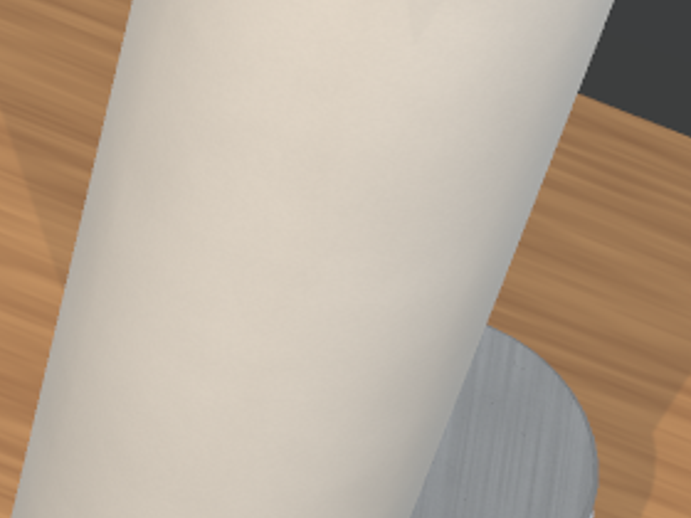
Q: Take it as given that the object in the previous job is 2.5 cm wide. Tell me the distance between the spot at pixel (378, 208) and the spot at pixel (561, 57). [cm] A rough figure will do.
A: 4 cm
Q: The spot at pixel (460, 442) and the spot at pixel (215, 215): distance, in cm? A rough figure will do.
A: 37 cm
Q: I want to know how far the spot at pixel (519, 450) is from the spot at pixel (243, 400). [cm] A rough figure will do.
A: 35 cm
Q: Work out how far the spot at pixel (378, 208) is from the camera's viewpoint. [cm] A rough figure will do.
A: 55 cm
